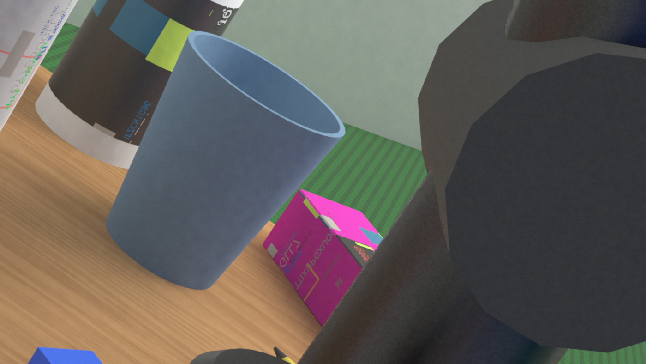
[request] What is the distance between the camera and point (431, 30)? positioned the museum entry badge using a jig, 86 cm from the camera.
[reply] approximately 422.1 cm
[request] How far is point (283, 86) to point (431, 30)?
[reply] approximately 351.7 cm
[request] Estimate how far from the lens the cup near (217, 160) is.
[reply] approximately 67.2 cm
